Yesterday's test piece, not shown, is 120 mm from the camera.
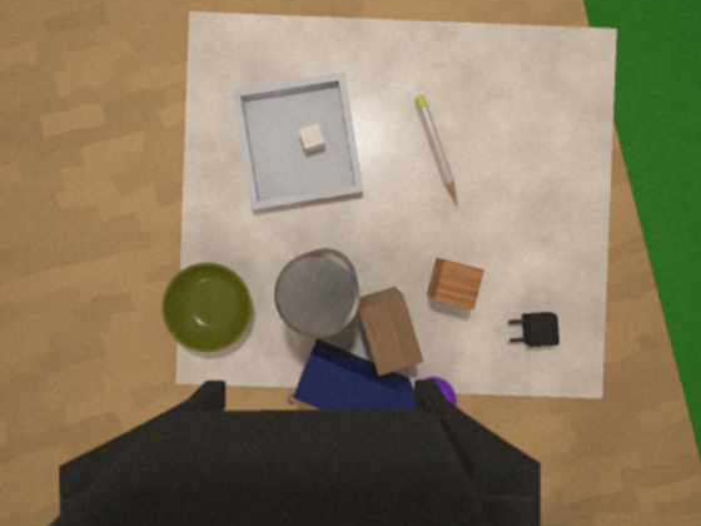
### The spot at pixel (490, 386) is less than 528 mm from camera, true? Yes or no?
yes

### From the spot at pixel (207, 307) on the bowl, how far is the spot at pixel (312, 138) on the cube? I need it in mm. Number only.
204

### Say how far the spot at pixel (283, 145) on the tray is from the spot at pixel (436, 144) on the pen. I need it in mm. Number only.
157

